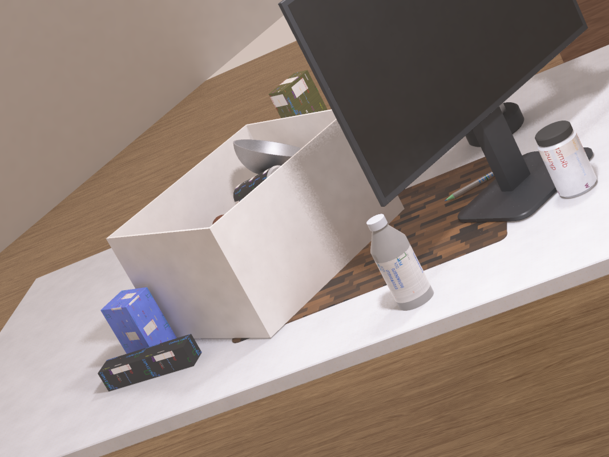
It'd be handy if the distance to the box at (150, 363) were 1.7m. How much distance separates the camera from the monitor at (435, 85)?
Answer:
The depth is 2.38m.
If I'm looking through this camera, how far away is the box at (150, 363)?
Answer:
Looks like 2.54m.
